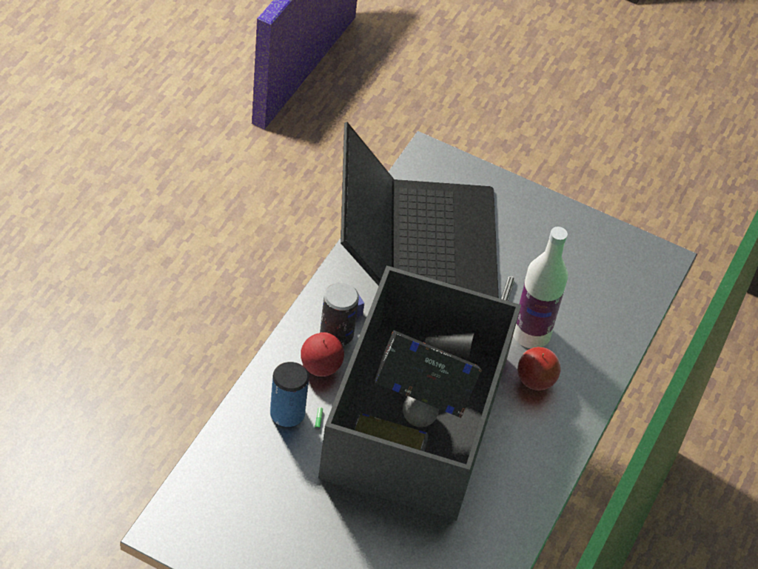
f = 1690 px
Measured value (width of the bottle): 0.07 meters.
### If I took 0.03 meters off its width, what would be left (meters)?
0.04 meters.

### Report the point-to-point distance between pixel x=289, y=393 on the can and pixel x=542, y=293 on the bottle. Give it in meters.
~0.48 meters.

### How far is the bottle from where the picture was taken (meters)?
~2.95 meters.

